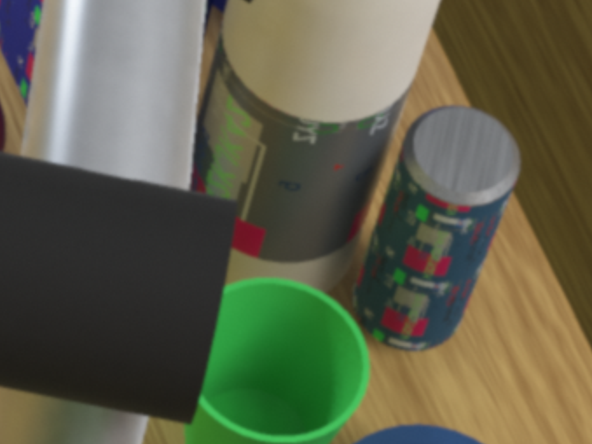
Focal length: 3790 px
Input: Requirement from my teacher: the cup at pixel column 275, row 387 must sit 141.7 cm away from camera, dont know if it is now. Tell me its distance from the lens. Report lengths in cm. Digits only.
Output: 173.6
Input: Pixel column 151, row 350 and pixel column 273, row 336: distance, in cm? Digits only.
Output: 77.4
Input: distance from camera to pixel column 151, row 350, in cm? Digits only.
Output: 93.9
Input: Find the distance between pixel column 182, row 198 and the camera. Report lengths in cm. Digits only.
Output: 95.5
